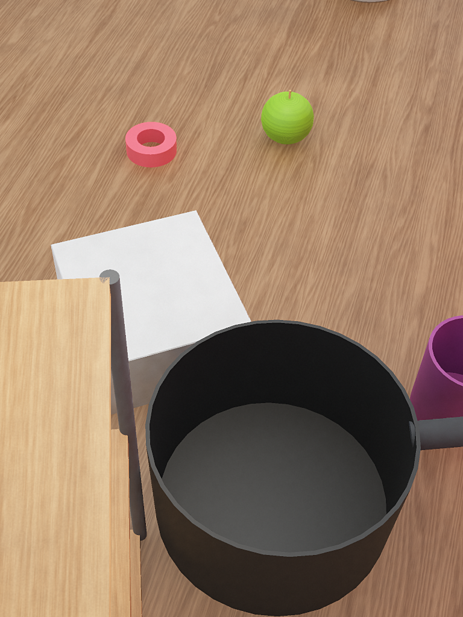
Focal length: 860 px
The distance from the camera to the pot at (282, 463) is 73.1cm.
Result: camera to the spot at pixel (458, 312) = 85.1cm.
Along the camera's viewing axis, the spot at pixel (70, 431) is 39.2cm out.
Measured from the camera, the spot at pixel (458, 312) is 85.1cm away.
